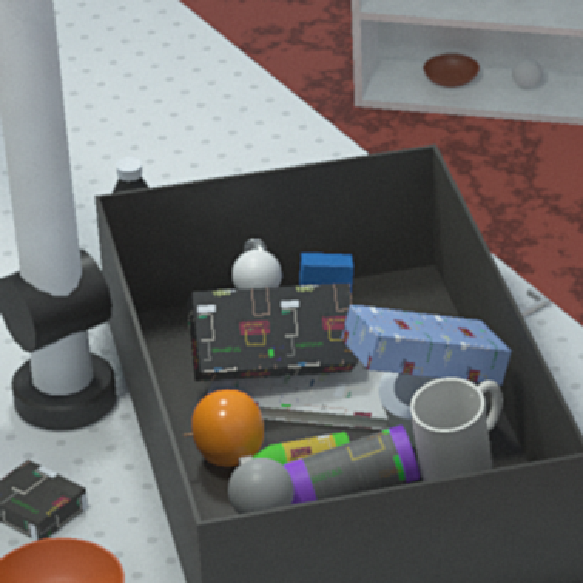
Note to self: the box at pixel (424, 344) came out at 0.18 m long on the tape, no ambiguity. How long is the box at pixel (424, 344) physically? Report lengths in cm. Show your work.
Actual span = 18.0 cm (your figure)
No estimate is needed, so the answer is 18.0 cm.
